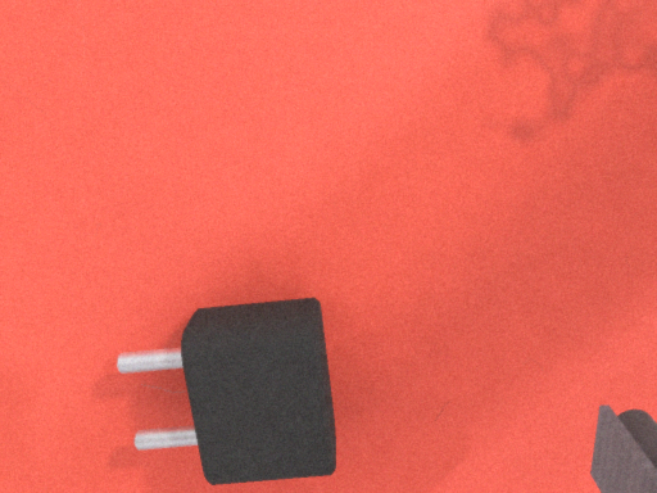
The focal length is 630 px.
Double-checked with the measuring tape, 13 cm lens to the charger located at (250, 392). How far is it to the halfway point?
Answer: 6.5 cm.
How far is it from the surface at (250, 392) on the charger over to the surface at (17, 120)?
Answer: 7.6 cm.
